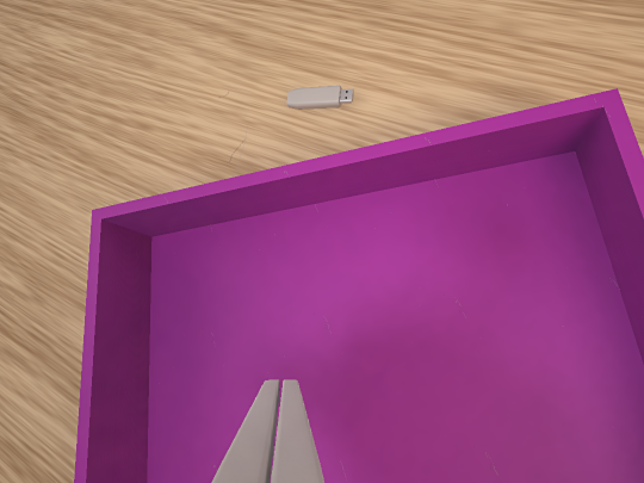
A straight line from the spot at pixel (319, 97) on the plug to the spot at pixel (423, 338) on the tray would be 0.14 m long.
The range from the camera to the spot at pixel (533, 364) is 0.18 m.
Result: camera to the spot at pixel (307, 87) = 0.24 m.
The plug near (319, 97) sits 0.24 m from the camera.
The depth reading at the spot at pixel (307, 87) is 0.24 m.
